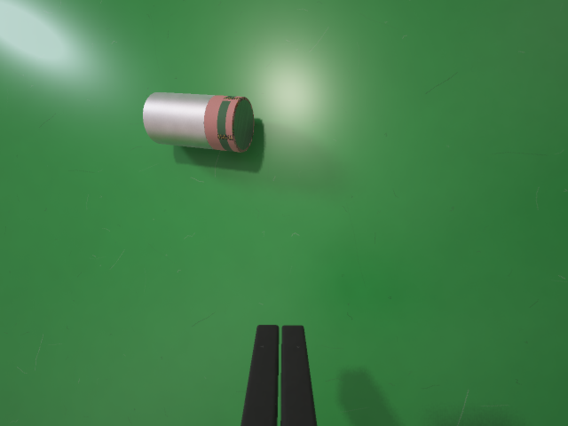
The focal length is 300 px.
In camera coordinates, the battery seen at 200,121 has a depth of 17.7 centimeters.
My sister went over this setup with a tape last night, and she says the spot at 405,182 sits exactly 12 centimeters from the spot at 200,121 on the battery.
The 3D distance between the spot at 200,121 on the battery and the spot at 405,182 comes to 12 centimeters.
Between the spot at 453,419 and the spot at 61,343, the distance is 25.8 centimeters.
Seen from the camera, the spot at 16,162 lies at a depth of 24.5 centimeters.
